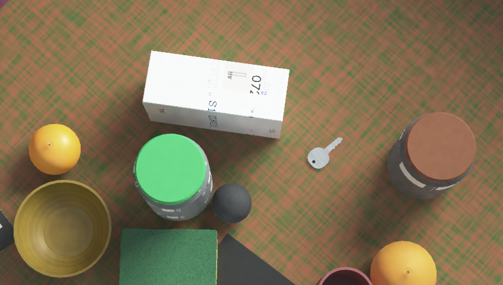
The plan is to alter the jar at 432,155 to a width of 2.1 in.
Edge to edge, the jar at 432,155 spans 3.2 in.
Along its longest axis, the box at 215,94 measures 6.3 in.
